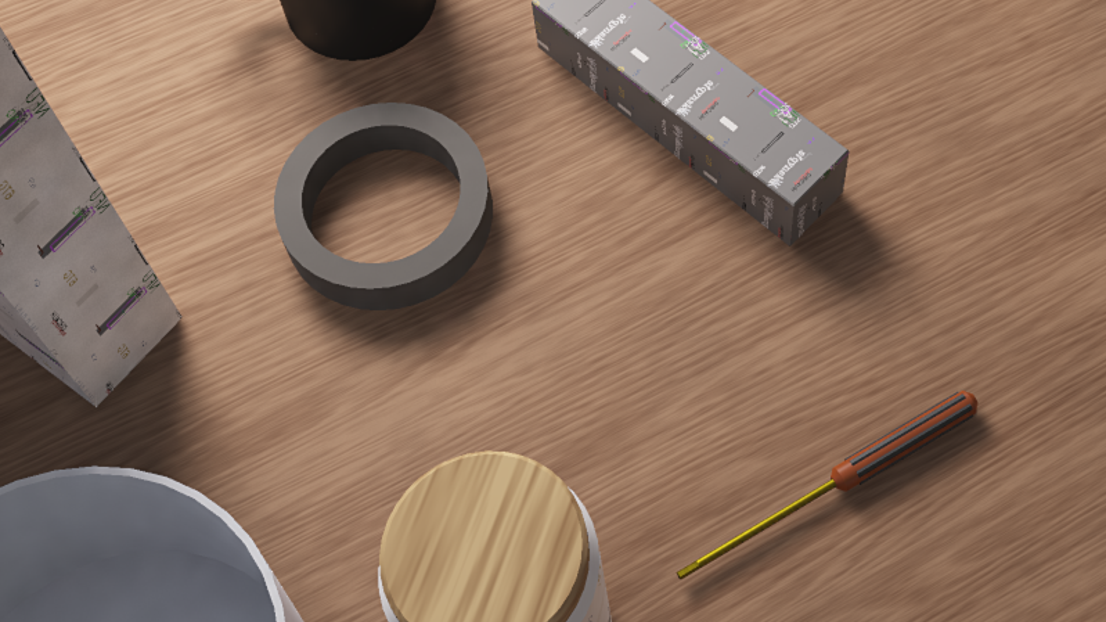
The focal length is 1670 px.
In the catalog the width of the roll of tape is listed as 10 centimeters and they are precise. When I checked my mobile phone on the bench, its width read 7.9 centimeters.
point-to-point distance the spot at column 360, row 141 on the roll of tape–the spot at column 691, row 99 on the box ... 16.7 centimeters
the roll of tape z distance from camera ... 82.7 centimeters
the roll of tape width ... 10 centimeters
